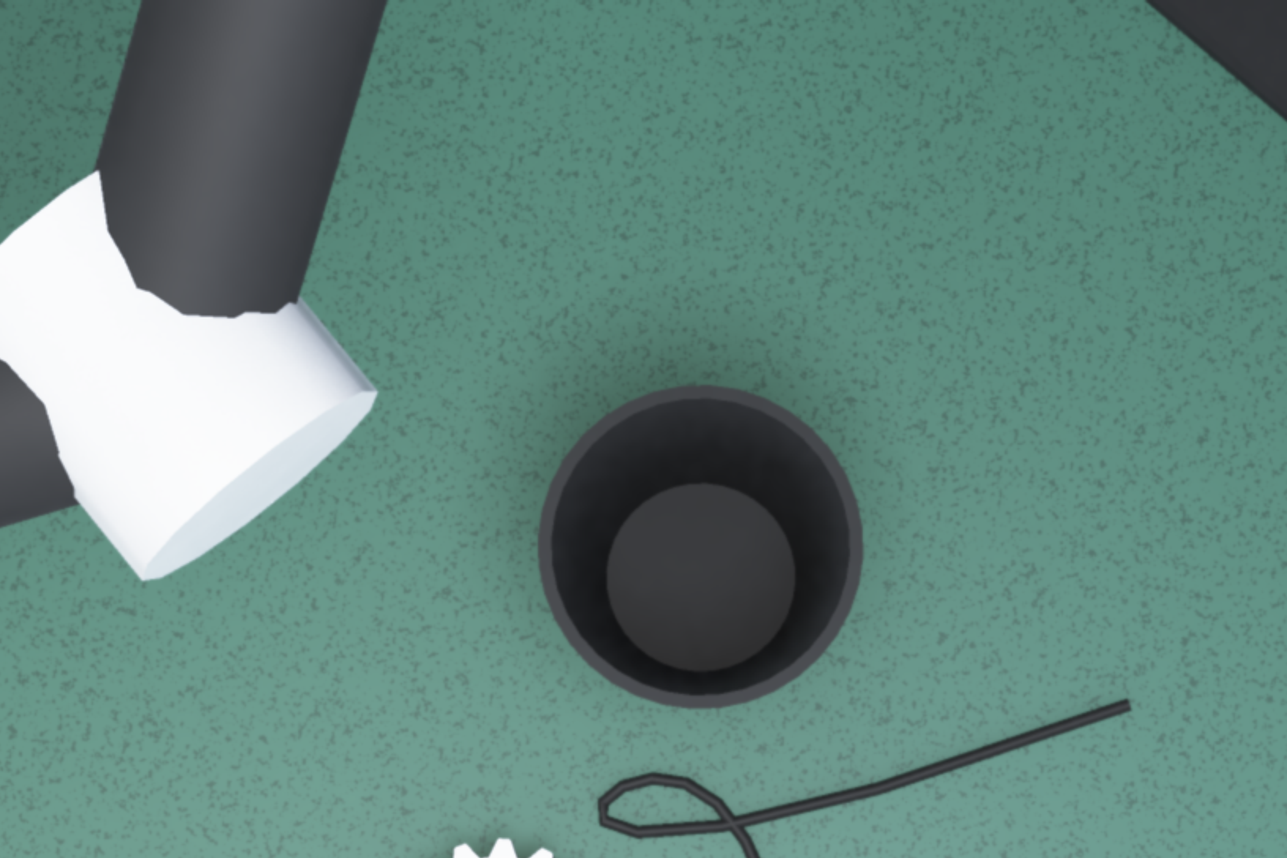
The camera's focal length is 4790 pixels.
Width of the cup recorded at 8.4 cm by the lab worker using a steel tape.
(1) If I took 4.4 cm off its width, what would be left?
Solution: 4 cm.
